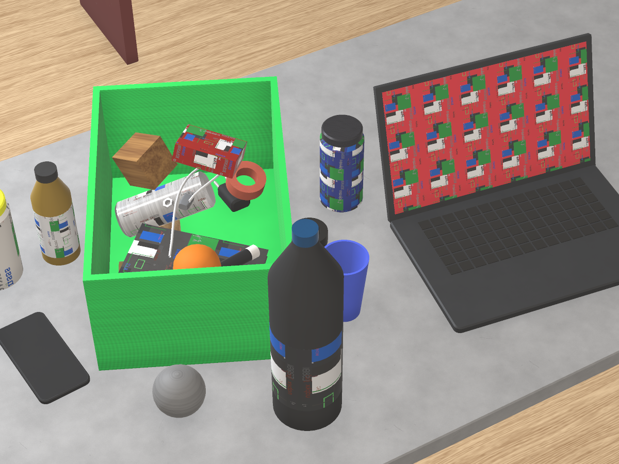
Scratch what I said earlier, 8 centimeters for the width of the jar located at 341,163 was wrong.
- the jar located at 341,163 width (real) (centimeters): 6
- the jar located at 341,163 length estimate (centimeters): 15
